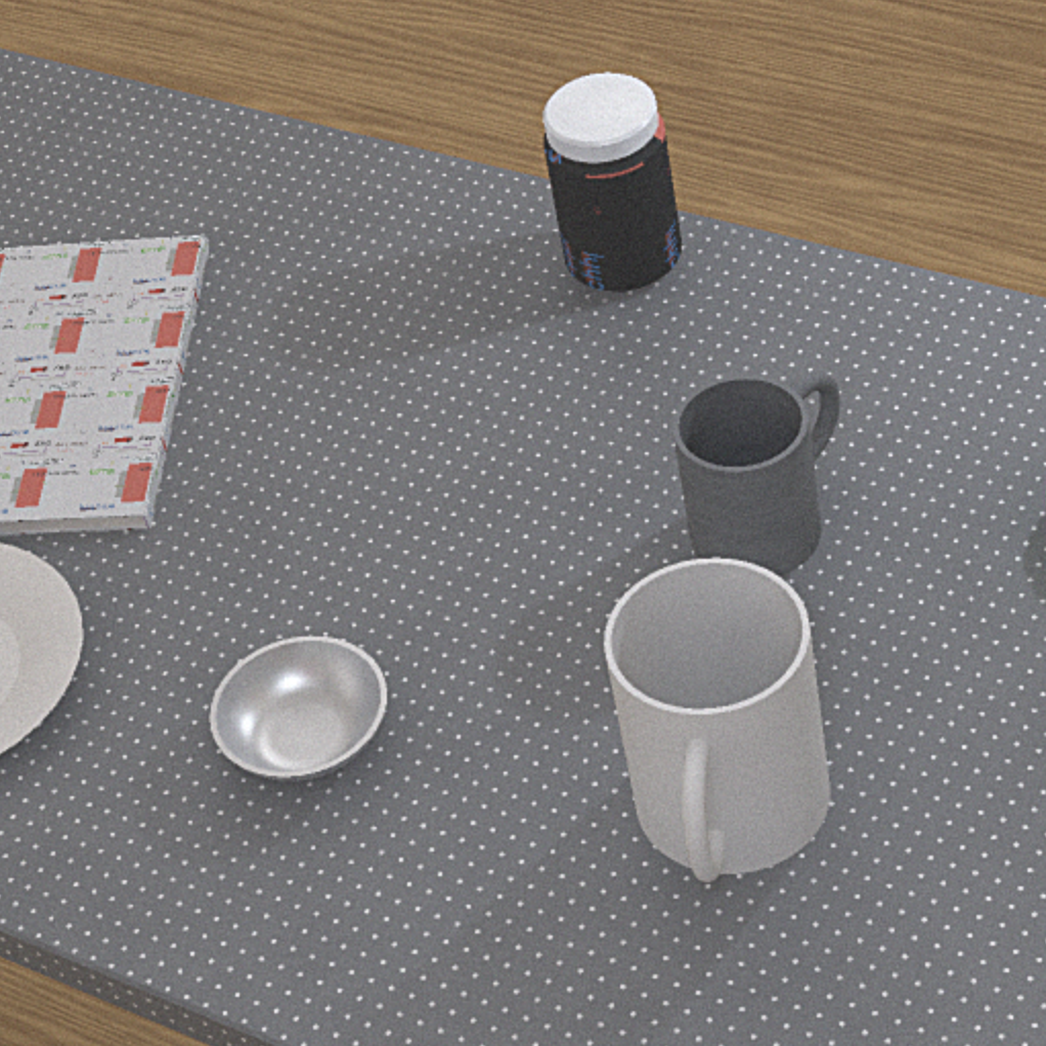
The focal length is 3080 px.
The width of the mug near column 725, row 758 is 0.09 metres.
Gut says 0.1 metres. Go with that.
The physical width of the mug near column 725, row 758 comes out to 0.09 metres.
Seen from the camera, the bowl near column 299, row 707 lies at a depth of 1.52 metres.
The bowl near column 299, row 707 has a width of 0.08 metres.
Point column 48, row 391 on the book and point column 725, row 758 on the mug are 0.51 metres apart.
